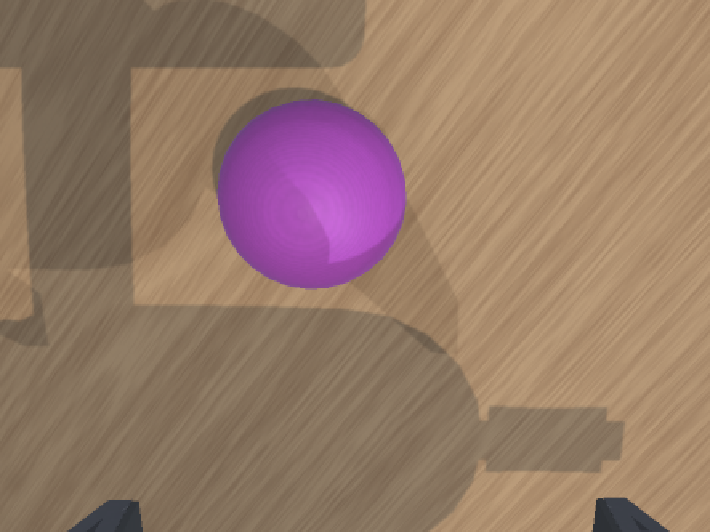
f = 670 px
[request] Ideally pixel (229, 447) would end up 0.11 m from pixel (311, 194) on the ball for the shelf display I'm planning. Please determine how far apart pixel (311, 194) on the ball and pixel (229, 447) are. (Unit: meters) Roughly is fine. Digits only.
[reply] 0.07
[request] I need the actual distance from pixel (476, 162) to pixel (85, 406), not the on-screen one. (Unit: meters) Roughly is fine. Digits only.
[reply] 0.1
